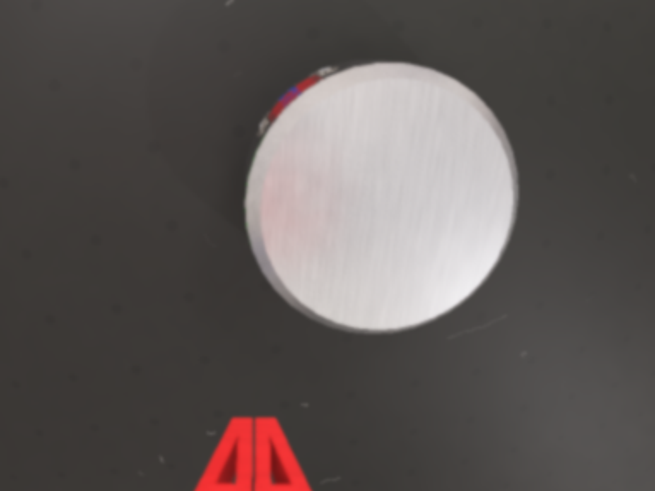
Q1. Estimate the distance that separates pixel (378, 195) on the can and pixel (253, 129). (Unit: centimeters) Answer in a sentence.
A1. That's roughly 5 centimeters.

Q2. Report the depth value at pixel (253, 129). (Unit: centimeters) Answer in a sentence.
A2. It's roughly 16.9 centimeters from the lens.

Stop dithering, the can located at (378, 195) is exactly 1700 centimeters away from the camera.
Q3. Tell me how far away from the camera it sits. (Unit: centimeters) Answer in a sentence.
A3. That 1700 centimeters doesn't fit this picture. I'd estimate 14.8 centimeters.

